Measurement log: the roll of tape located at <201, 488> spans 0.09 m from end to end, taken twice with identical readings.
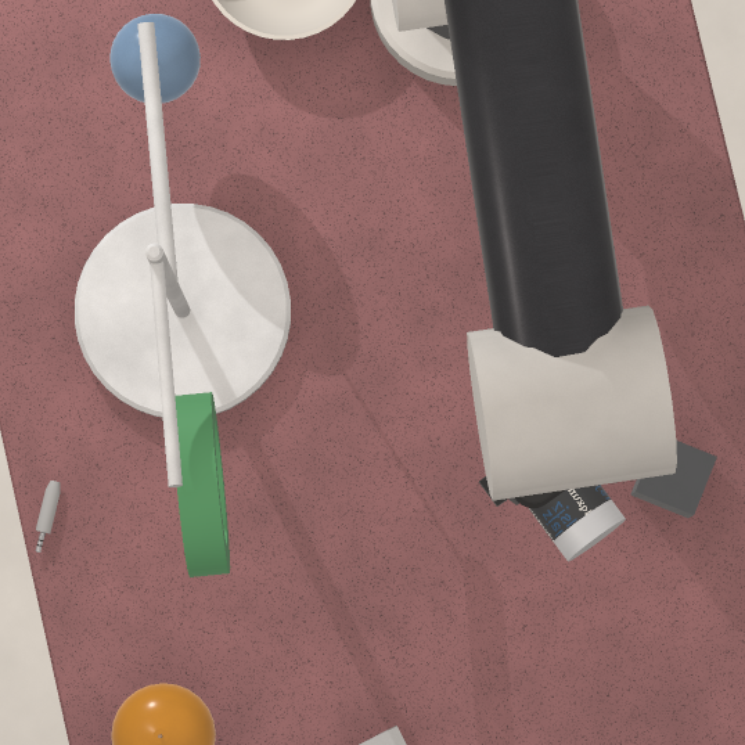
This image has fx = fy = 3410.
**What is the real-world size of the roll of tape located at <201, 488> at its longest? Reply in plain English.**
0.09 m.

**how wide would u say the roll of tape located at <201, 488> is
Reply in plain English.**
0.02 m

